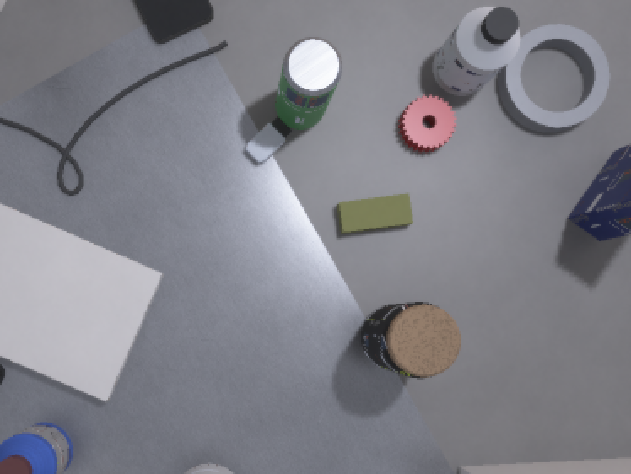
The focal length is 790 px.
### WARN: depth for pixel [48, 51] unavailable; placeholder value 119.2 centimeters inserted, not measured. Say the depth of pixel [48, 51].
Somewhere near 83.1 centimeters.

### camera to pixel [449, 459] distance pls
The depth is 83.2 centimeters.

